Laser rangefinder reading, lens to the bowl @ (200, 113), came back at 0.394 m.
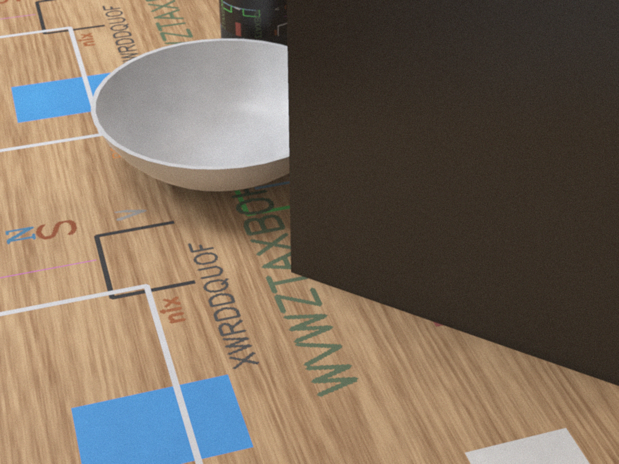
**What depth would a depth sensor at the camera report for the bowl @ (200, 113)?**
0.394 m.

